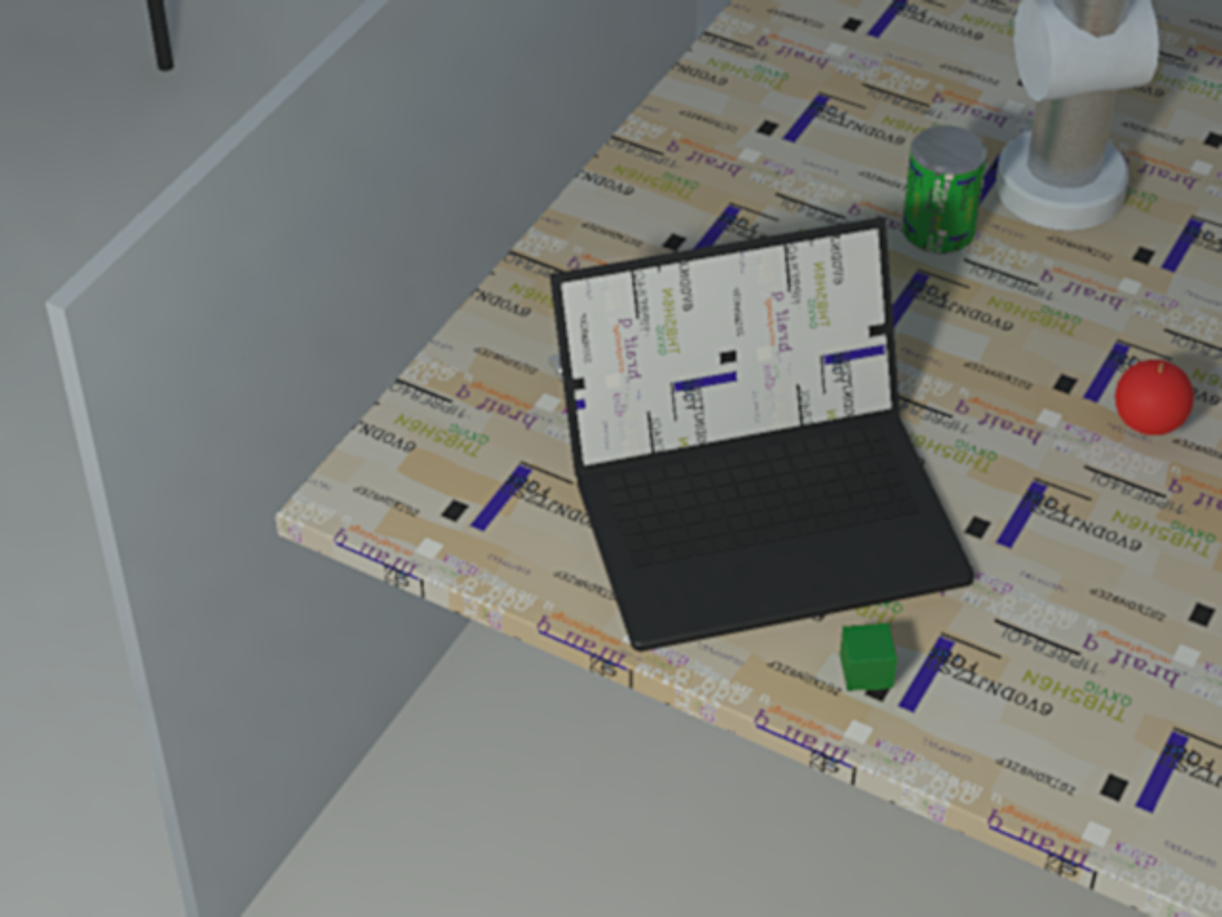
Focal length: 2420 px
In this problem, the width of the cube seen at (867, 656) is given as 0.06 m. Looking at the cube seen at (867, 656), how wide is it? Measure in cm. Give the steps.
Real size ≈ 6.0 cm (as stated)
No estimate is needed, so the answer is 6.0 cm.
